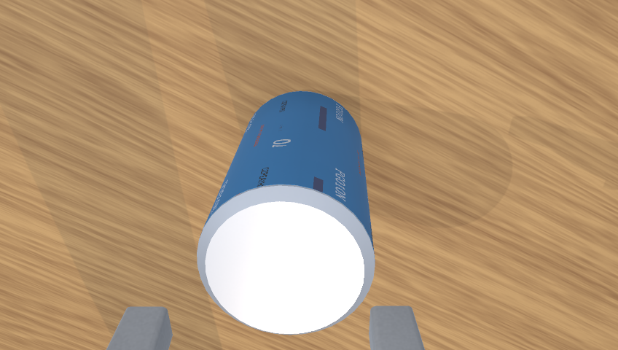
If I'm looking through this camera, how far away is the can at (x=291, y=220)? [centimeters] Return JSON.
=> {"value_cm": 18.6}
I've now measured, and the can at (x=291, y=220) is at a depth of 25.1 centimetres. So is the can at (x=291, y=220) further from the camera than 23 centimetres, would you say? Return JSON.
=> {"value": true}
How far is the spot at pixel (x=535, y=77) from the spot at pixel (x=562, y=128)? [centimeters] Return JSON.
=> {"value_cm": 4.7}
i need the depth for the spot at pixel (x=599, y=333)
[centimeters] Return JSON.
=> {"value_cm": 47.6}
